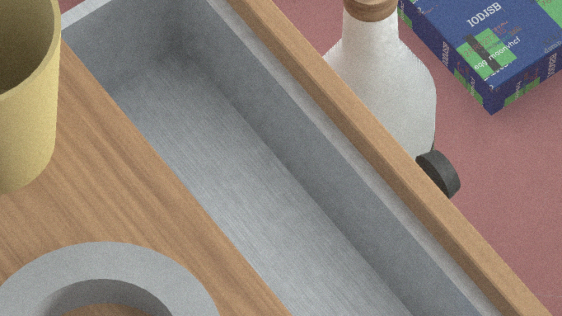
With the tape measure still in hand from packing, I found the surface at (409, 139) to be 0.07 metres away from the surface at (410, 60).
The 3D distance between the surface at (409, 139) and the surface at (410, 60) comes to 0.07 metres.
